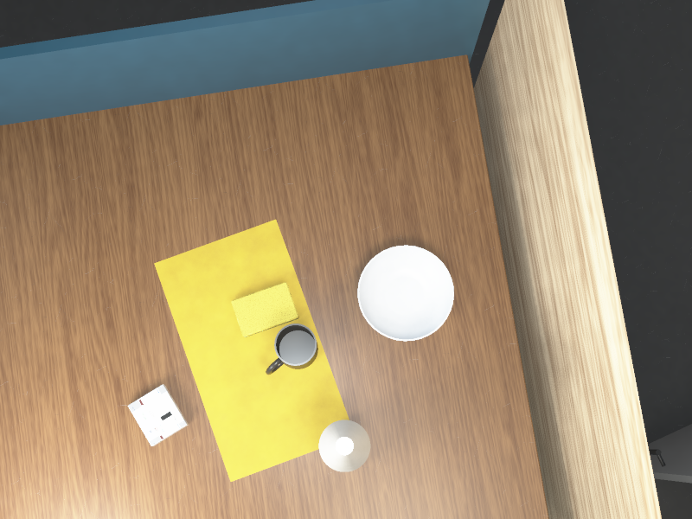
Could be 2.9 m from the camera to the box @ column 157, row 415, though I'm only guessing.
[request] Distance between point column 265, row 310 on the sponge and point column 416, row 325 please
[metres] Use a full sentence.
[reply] A string stretched from point column 265, row 310 on the sponge to point column 416, row 325 would measure 0.29 m.
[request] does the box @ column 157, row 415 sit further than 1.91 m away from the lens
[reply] Yes.
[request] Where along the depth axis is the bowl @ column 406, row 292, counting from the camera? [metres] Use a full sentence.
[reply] The bowl @ column 406, row 292 has a depth from the camera of 2.4 m.
